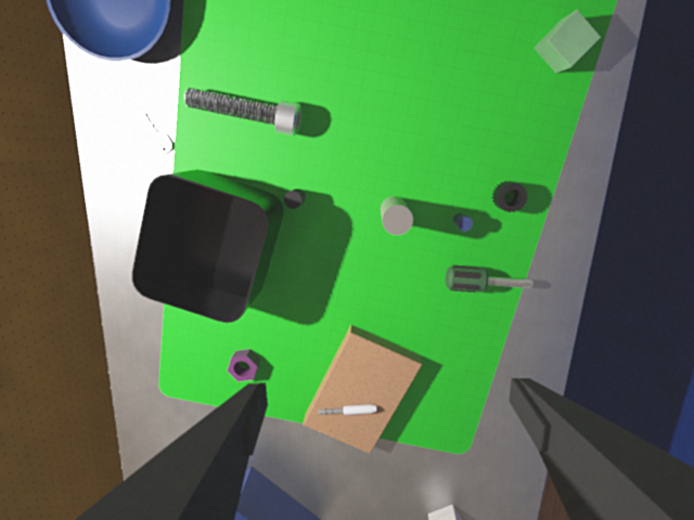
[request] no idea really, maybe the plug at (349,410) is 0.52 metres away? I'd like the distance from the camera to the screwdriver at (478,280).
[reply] 0.424 metres
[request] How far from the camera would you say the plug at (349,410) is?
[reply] 0.469 metres
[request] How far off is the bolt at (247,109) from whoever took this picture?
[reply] 0.393 metres
